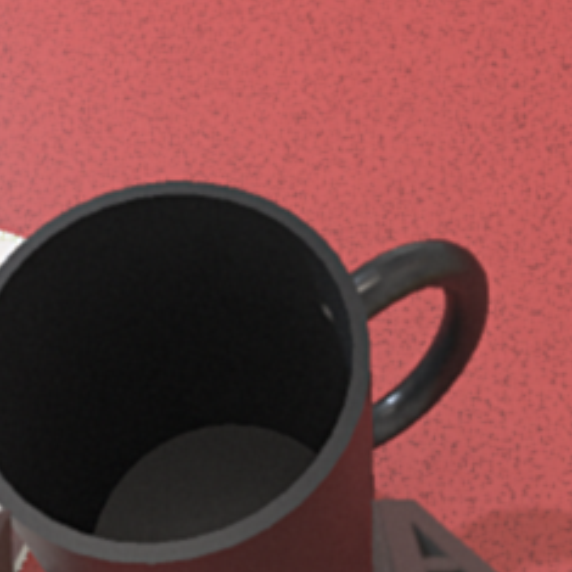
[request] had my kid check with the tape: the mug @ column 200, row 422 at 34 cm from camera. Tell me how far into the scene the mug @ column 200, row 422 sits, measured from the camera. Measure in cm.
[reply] 34 cm
